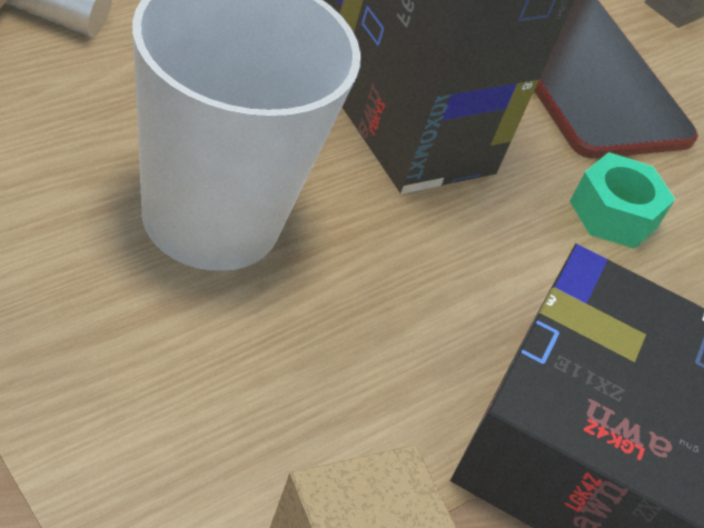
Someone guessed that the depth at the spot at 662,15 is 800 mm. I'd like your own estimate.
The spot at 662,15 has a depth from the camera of 694 mm.
